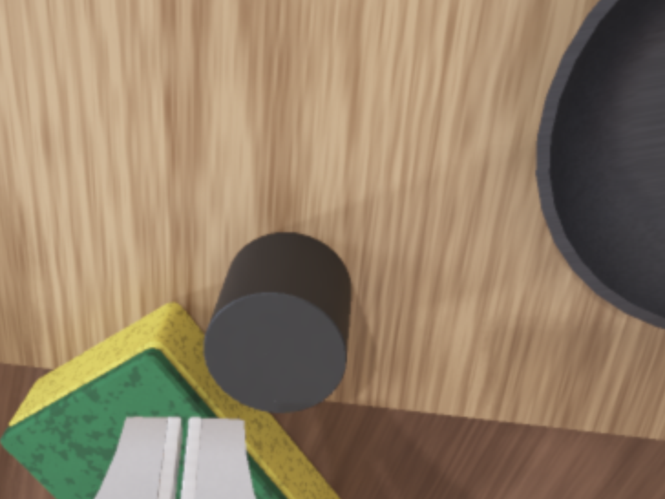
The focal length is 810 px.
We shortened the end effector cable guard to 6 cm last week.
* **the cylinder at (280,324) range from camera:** 20 cm
